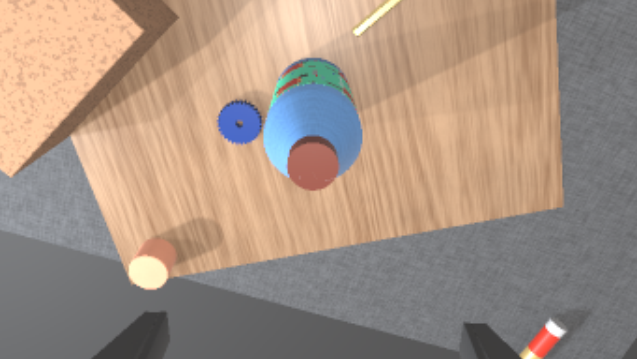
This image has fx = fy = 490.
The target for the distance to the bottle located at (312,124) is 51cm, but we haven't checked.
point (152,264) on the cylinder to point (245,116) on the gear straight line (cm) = 17
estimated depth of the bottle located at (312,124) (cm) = 29.7
